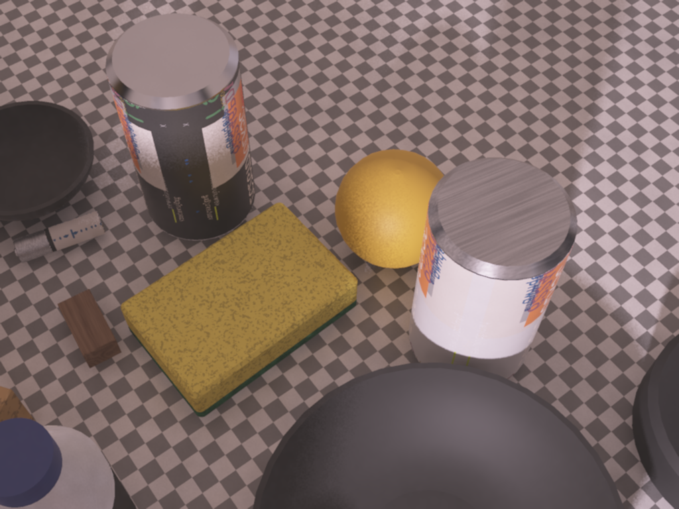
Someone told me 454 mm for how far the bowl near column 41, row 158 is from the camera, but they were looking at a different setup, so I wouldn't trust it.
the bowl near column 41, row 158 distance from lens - 550 mm
